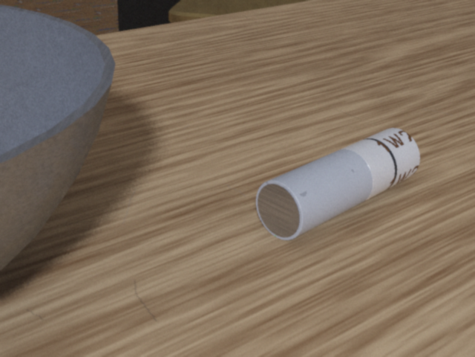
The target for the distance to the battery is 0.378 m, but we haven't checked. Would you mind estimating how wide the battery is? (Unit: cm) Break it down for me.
Depth: about 25.3 cm
Endpoints: (325, 156), (351, 208)
Size in the image = sqrt((351 - 325)^2 + (208 - 156)^2) = 58 px
Focal length: about 720 px
Actual size = depth * size in the image / focal length = 25.3 * 58 / 720 = 2.0 cm
